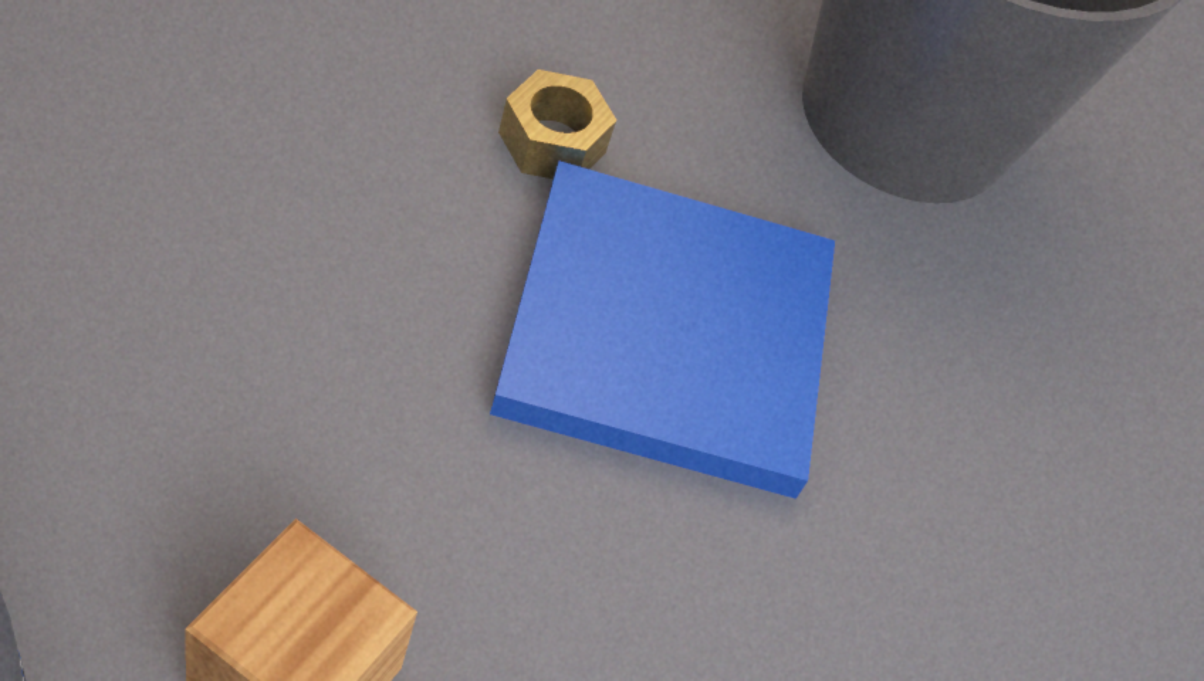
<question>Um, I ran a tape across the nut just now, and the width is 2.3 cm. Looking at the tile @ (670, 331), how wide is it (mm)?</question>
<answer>60</answer>
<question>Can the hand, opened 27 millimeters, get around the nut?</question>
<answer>Yes</answer>
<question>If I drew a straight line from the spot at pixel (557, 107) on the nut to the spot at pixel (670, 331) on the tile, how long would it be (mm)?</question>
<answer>63</answer>
